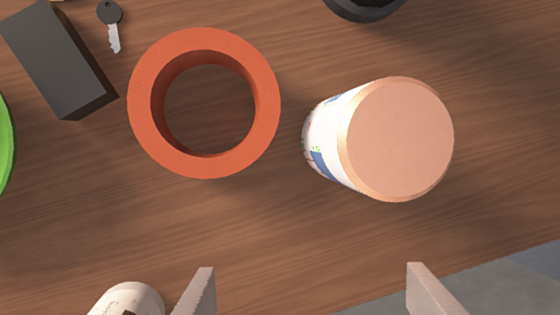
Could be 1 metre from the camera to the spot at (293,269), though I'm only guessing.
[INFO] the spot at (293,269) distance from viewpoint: 0.31 metres
